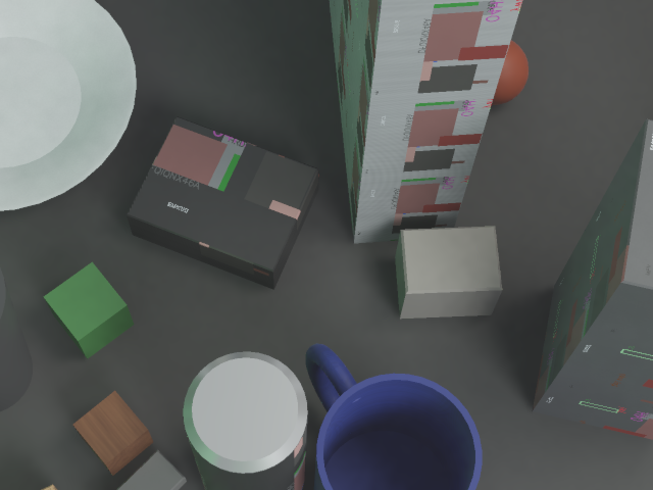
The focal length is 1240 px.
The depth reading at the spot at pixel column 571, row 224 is 706 millimeters.
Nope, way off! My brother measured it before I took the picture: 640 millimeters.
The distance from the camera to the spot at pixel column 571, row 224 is 640 millimeters.
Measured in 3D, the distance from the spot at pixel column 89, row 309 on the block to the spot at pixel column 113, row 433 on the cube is 61 millimeters.
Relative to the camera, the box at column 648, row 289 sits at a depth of 438 millimeters.
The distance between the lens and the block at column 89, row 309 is 586 millimeters.
